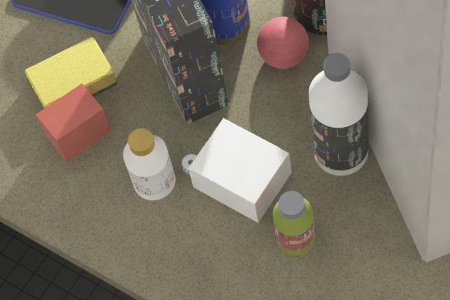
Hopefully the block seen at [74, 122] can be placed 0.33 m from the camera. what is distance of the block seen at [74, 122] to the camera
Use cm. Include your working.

Physical size ≈ 7.5 cm
Opposite edges: (48, 140), (99, 104)
Apparent size = sqrt((99 - 48)^2 + (140 - 104)^2) = 62 px
Focal length ≈ 1350 px
Distance from the camera = focal length * physical size / apparent size = 1350 * 7.5 / 62 = 163.3 cm
